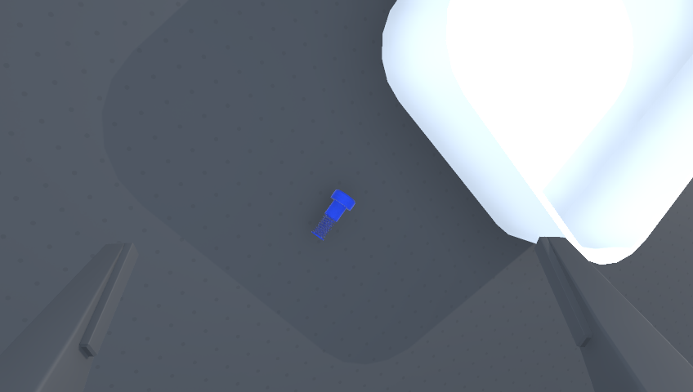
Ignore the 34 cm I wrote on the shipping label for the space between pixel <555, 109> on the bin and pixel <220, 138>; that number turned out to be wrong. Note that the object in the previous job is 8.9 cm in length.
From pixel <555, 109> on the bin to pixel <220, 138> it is 20.5 cm.
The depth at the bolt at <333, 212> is 22.3 cm.
